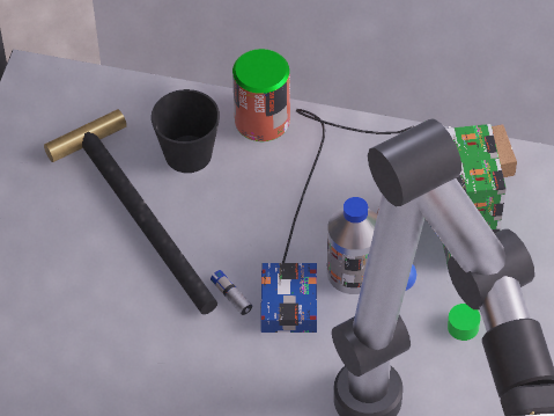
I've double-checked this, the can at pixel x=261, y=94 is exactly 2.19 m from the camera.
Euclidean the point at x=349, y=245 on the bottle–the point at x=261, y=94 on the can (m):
0.22
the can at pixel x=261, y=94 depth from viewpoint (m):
2.19
